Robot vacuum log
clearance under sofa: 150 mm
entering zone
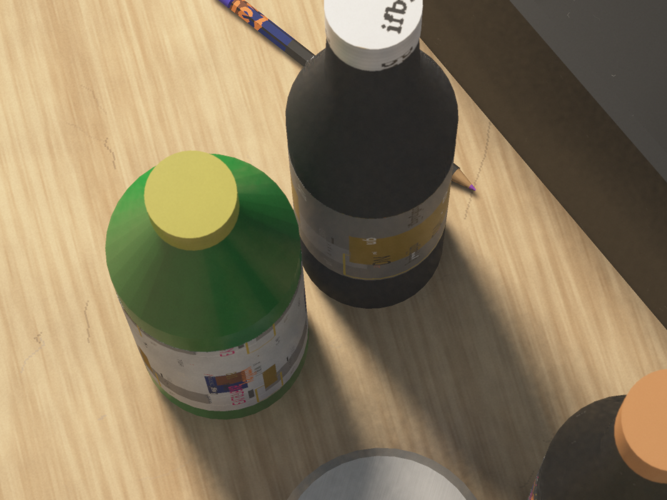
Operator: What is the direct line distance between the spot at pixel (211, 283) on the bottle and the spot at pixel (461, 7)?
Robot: about 176 mm
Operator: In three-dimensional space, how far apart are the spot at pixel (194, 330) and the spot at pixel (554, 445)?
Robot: about 129 mm
